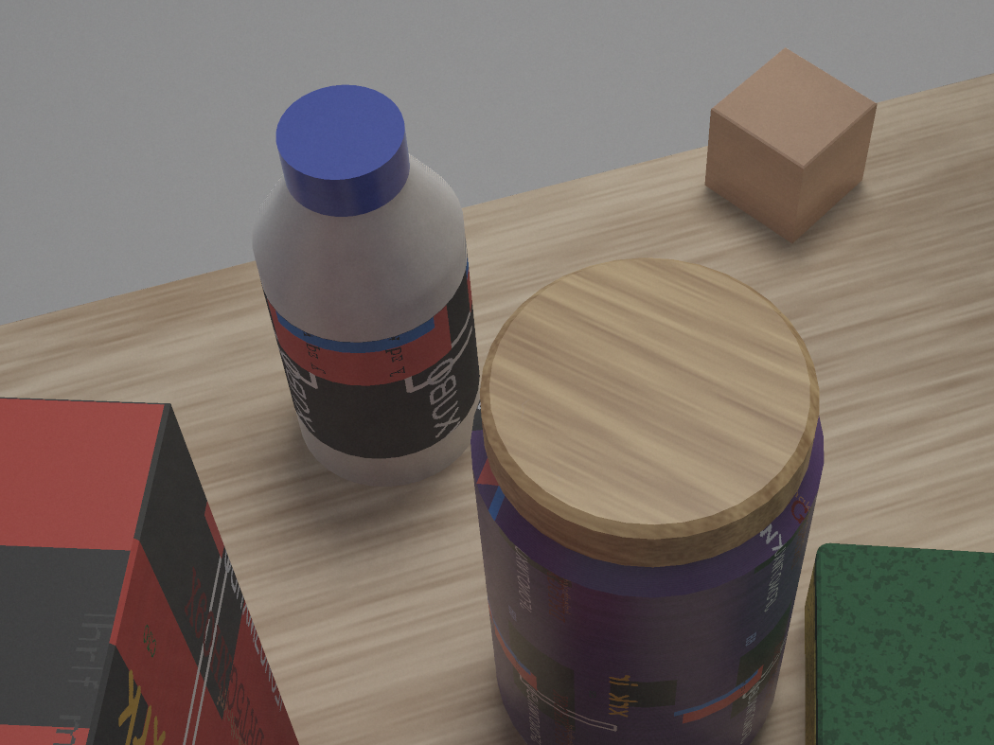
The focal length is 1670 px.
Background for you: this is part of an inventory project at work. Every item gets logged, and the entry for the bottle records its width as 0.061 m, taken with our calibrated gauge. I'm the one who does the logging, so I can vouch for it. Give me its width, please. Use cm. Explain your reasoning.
Actual span = 6.1 cm (your figure)
Answer: 6.1 cm
